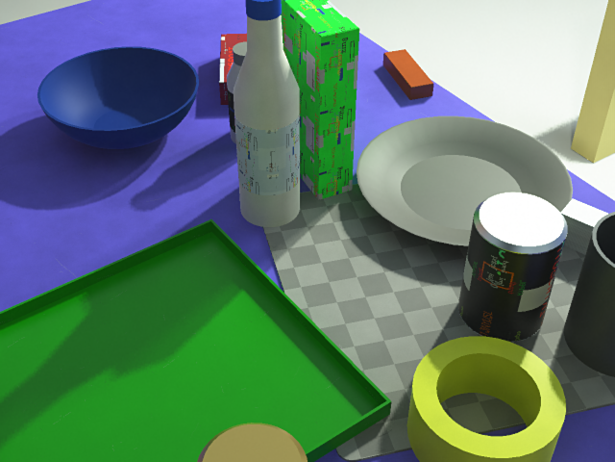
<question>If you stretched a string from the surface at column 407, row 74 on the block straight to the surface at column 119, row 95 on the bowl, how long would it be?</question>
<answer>34.6 centimetres</answer>
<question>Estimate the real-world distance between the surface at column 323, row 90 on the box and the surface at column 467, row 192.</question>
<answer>19.6 centimetres</answer>
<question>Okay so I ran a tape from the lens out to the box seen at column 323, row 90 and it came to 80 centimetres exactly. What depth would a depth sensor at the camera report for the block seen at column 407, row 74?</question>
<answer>104.9 centimetres</answer>
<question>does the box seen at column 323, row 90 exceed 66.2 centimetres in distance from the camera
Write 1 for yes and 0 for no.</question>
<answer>1</answer>
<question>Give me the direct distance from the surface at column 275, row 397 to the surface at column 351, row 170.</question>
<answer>28.7 centimetres</answer>
